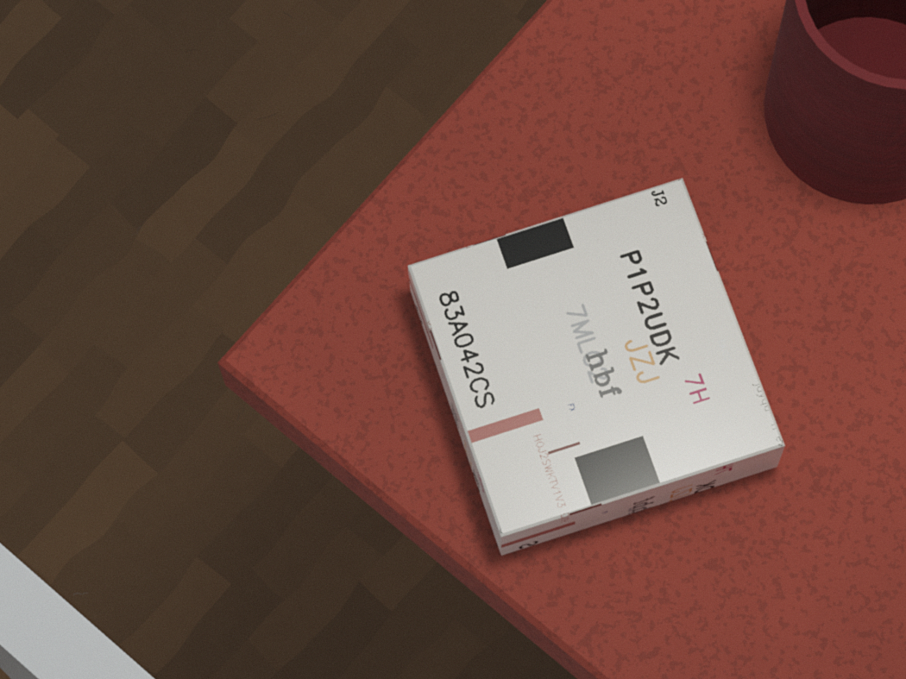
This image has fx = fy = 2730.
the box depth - 0.845 metres
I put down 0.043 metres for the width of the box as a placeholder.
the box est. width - 0.093 metres
